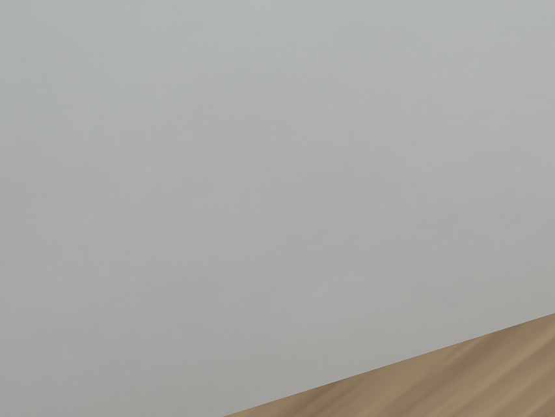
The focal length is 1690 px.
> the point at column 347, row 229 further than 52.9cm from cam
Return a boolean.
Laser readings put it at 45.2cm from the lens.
false
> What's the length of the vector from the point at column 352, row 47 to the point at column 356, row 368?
18.4cm
